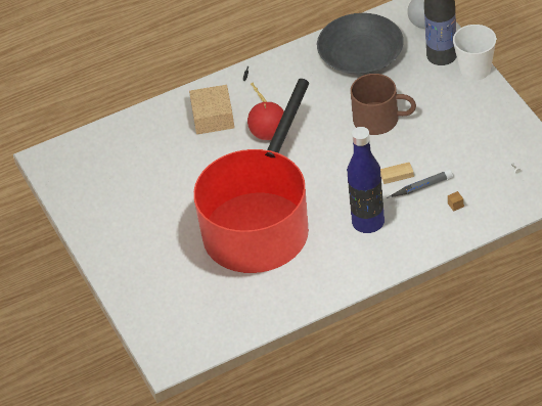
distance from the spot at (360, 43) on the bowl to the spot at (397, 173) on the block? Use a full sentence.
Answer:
In the real scene, the spot at (360, 43) on the bowl and the spot at (397, 173) on the block are separated by 0.37 meters, point to point.
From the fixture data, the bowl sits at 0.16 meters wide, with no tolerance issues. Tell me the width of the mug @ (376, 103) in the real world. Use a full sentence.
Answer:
The span of the mug @ (376, 103) from edge to edge is 0.11 meters.
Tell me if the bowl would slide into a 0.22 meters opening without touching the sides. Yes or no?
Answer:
yes
